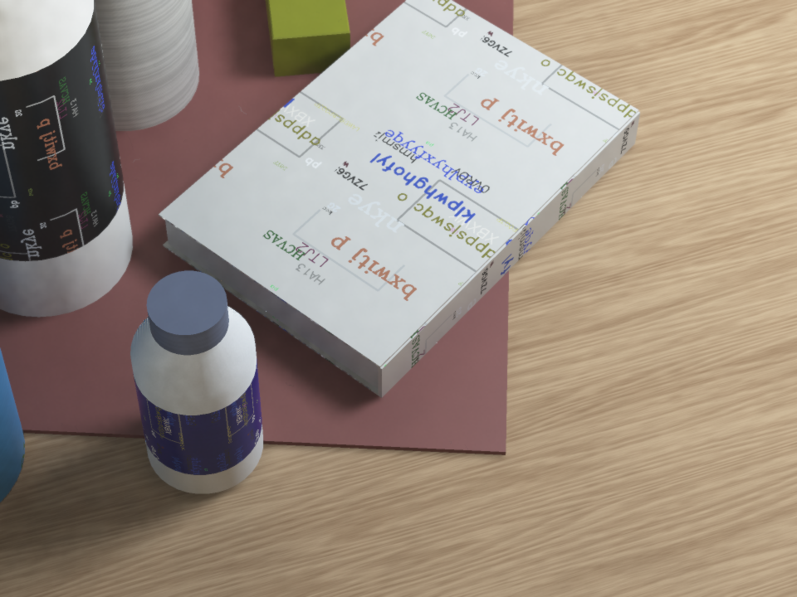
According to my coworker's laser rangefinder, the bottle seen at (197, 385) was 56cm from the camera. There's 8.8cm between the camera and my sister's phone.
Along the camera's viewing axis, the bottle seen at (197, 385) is 56cm out.
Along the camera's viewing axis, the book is 65.6cm out.
